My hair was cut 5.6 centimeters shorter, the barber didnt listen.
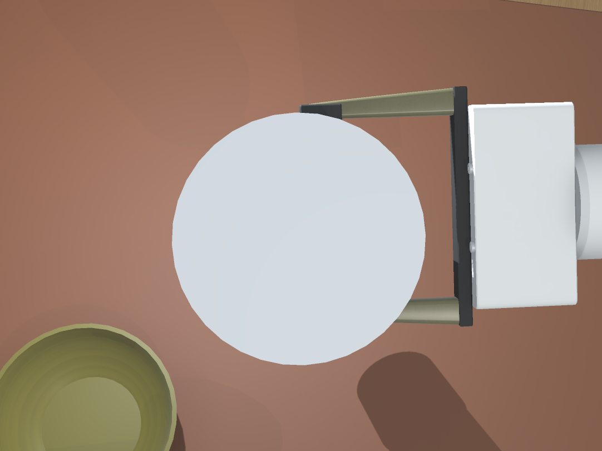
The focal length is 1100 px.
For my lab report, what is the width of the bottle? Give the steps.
Depth ≈ 33.0 cm
Opposite edges: (186, 295), (411, 182)
Apparent span = √((411 − 186)² + (295 − 182)²) = 252 px
True span = depth × apparent span ÷ focal length = 33.0 × 252 ÷ 1100 = 7.6 cm
